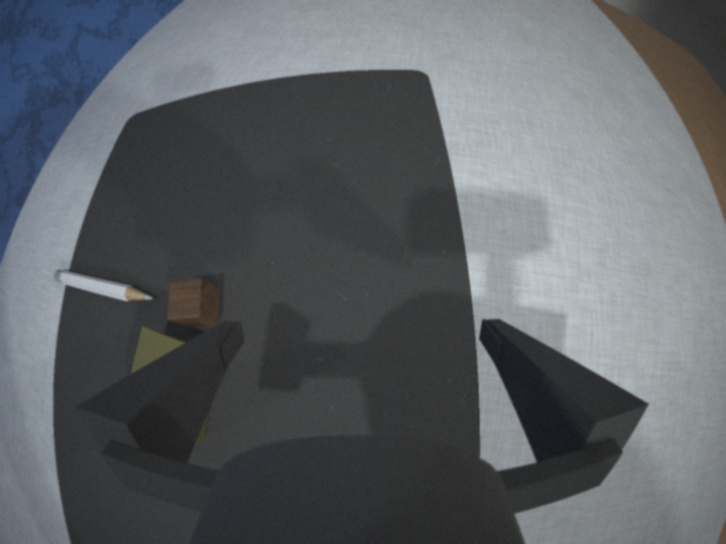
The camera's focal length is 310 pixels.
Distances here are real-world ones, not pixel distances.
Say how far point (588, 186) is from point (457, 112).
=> 4.7 inches.
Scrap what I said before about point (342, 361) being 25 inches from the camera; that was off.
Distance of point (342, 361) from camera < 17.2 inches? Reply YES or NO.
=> YES.
